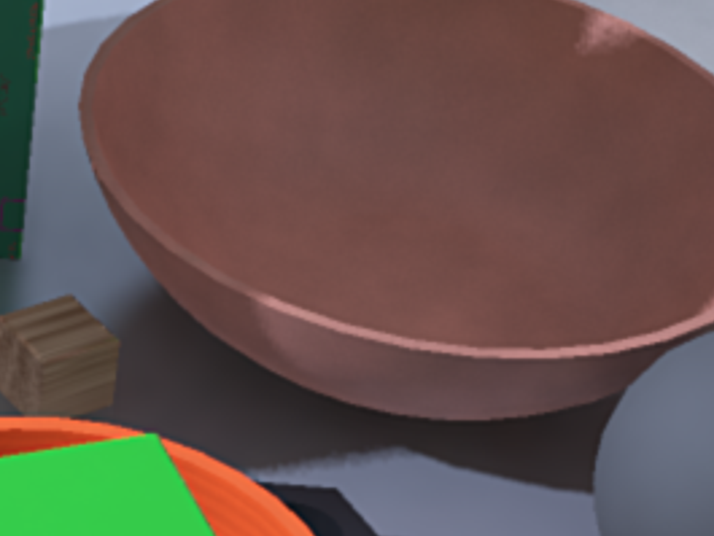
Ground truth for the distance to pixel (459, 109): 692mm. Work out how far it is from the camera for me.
692mm
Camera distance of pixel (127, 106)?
approx. 641mm
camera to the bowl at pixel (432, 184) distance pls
approx. 686mm
